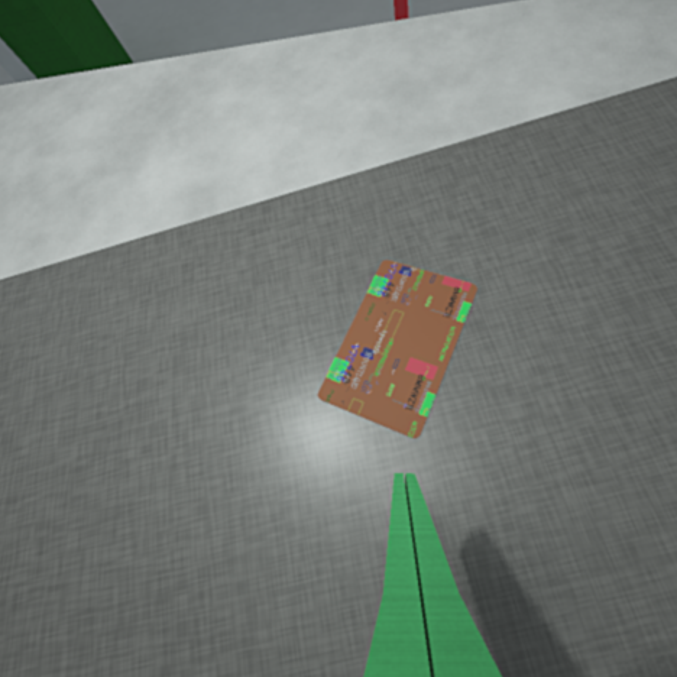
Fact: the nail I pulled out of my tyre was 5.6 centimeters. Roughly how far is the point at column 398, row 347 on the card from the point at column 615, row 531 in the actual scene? 11.7 centimeters
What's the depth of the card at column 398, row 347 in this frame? 19.3 centimeters
